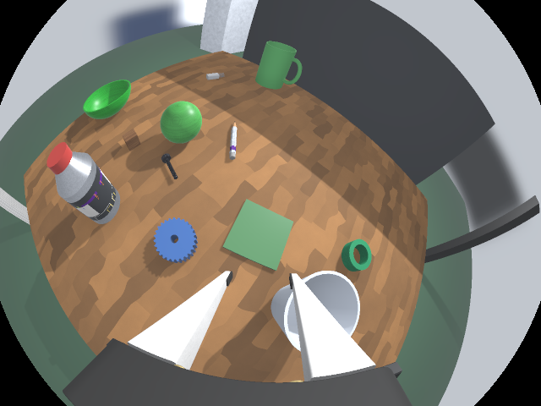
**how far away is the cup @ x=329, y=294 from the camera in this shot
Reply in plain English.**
I'd estimate 17.8 cm.

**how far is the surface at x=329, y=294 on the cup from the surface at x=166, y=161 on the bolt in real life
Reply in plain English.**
Roughly 27.6 cm.

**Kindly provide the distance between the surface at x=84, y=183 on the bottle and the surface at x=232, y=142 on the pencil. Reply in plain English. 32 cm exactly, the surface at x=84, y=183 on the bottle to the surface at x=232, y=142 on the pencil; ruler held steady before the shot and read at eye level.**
I get 32 cm.

